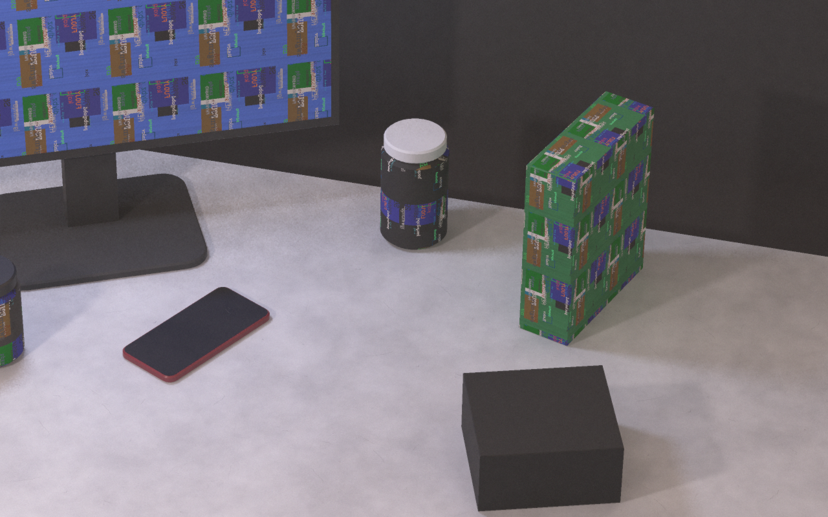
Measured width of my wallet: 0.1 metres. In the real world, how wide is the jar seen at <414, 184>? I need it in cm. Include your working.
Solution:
Distance ~ 331.3 cm
Edges: (380, 184), (447, 184)
Apparent size = 447 - 380 = 67 px
Focal length ~ 3150 px
Actual size = distance * apparent size / focal length = 331.3 * 67 / 3150 = 7.0 cm
